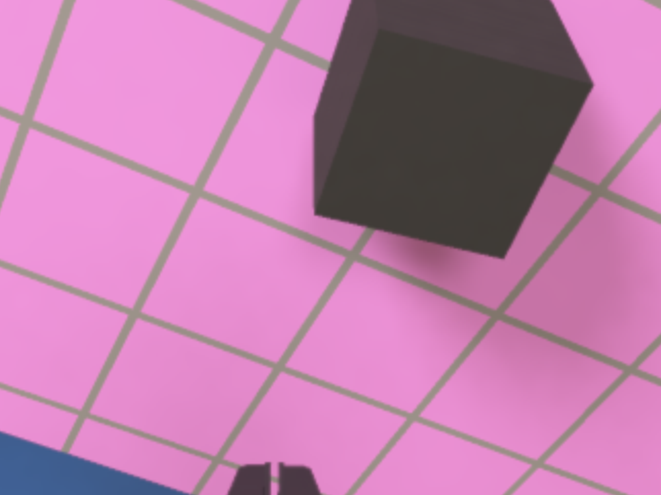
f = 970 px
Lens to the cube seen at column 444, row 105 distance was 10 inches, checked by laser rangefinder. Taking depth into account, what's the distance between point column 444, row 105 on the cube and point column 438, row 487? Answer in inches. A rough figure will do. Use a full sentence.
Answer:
A straight line from point column 444, row 105 on the cube to point column 438, row 487 would be 9 inches long.
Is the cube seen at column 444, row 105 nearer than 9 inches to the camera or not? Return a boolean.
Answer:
false
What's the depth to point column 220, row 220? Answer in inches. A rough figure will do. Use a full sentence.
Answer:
Seen from the camera, point column 220, row 220 lies at a depth of 13 inches.
